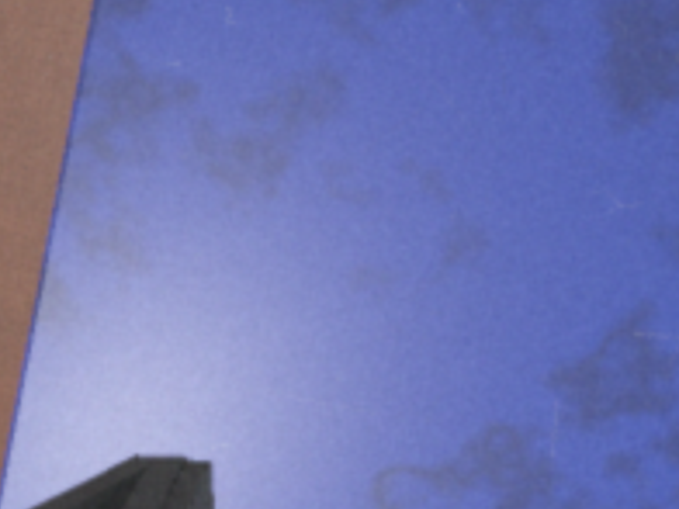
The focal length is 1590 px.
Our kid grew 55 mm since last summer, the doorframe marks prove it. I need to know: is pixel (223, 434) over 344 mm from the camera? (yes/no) Yes.
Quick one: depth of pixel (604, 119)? 432 mm.
